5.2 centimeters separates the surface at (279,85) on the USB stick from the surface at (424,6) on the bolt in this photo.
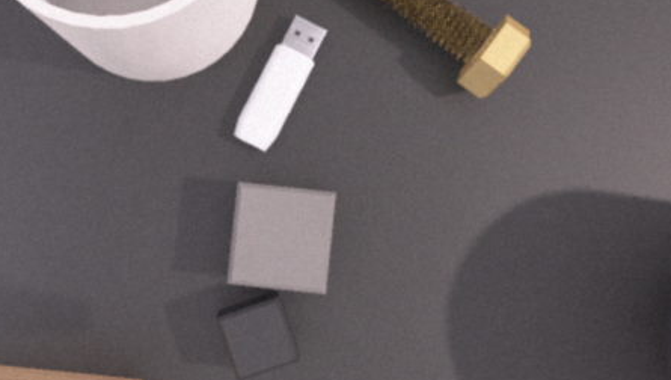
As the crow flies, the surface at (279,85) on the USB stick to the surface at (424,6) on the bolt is 5.2 centimeters.
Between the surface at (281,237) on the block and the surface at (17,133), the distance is 9.7 centimeters.
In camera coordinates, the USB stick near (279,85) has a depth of 24.1 centimeters.
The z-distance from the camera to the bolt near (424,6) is 23.7 centimeters.
